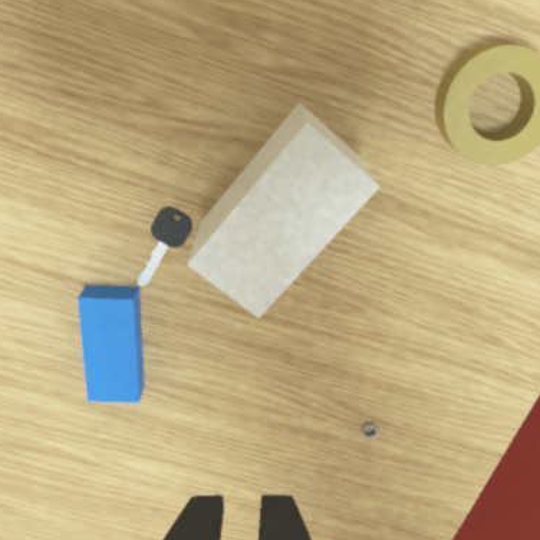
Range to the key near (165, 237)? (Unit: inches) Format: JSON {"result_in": 13.8}
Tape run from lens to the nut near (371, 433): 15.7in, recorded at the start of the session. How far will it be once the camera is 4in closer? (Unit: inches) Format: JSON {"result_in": 11.7}
